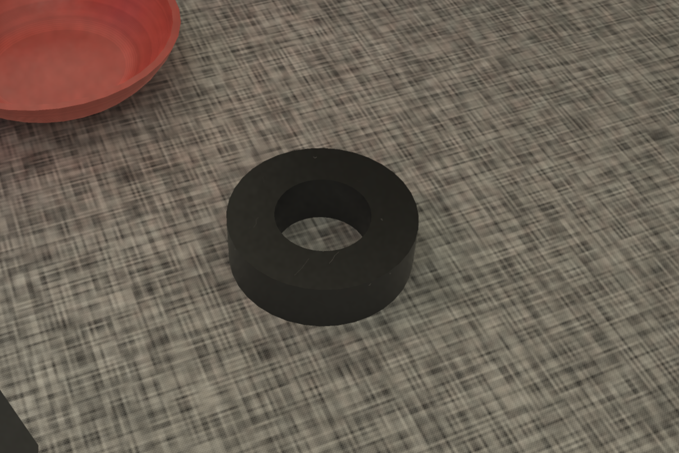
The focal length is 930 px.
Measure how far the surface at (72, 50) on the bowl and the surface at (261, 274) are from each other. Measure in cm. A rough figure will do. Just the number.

15

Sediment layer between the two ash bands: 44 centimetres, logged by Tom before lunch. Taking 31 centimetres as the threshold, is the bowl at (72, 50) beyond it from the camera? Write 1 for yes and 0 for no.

1

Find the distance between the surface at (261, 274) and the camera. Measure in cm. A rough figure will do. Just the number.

29

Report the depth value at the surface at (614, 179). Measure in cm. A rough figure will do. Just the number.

35

